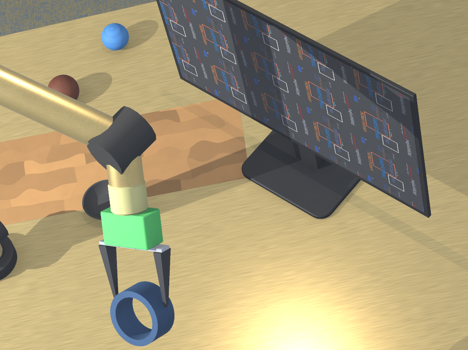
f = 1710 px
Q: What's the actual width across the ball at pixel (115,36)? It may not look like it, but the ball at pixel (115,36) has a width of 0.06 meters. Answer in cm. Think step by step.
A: Real span = 6.0 cm (as stated)
So the width is 6.0 cm.
